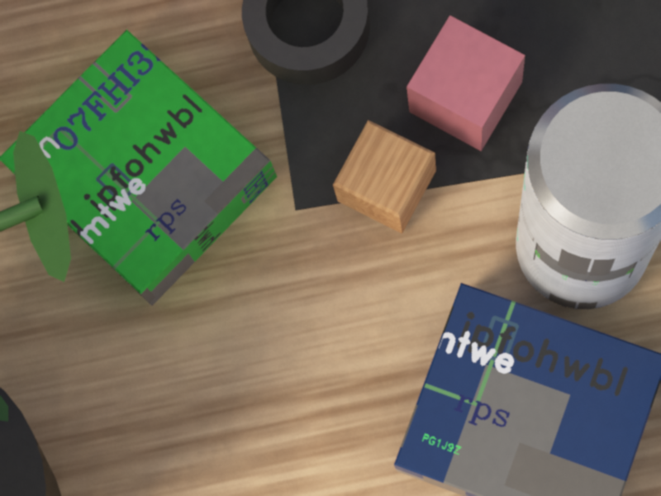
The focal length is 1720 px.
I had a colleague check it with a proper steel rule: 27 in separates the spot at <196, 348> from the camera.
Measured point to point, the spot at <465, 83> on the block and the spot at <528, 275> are 3.1 in apart.
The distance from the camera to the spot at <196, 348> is 27 in.
